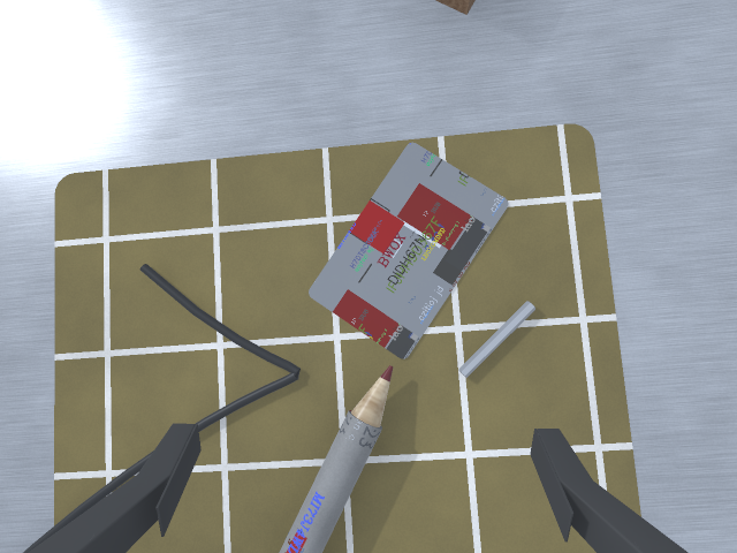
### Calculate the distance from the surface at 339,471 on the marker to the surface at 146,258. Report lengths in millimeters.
Around 133 mm

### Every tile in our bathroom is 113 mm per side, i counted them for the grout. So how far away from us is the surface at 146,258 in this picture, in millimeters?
Around 249 mm

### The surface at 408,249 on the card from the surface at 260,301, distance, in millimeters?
Around 72 mm

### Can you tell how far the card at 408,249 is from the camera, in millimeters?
Around 238 mm

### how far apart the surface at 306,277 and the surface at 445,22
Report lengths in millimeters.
Around 137 mm

